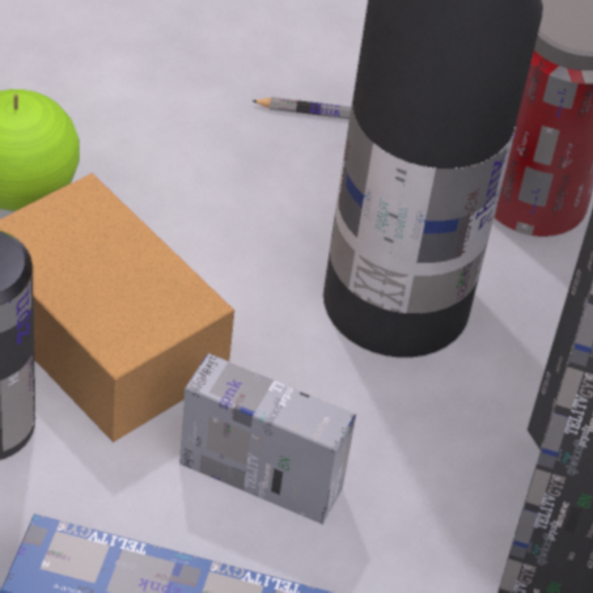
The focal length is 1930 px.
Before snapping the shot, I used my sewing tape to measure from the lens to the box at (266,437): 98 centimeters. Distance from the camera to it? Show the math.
Depth = 98.0 cm (as stated)
Answer: 98.0 cm
